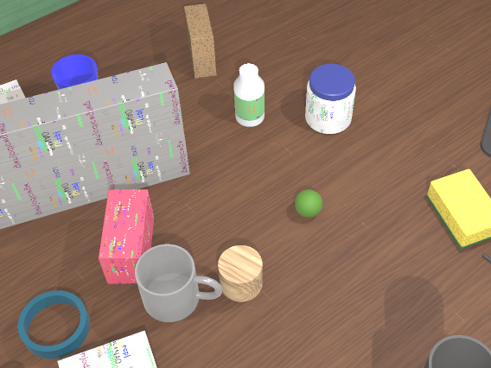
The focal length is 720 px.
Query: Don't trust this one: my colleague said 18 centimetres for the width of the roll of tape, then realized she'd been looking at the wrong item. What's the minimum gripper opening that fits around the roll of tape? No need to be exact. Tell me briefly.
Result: Looks like 9 centimetres.
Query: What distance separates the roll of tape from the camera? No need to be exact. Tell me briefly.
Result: 101 centimetres or so.
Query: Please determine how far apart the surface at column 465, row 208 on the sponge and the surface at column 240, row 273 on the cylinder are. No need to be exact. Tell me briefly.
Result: It comes to 35 centimetres.
